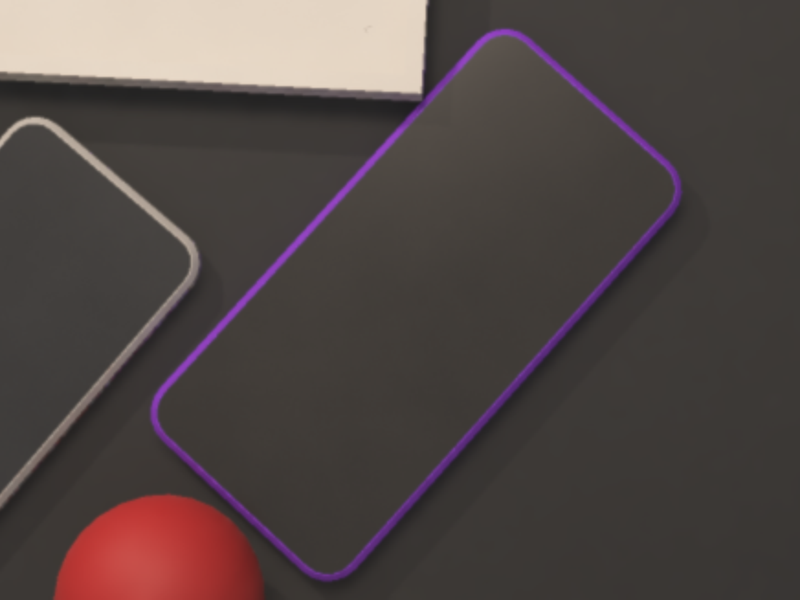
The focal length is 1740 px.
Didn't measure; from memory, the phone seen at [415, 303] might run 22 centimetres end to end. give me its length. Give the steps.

Depth ≈ 50.5 cm
Endpoints: (233, 505), (598, 103)
Size in pixels = √((598 − 233)² + (505 − 103)²) = 543 px
True size = depth × size in pixels / focal length = 50.5 × 543 / 1740 = 15.8 cm
